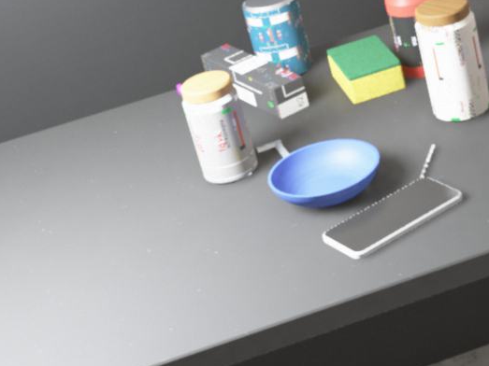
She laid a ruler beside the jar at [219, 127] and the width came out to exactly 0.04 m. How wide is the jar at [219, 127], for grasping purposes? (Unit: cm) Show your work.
Real span = 4.0 cm (your figure)
Answer: 4.0 cm
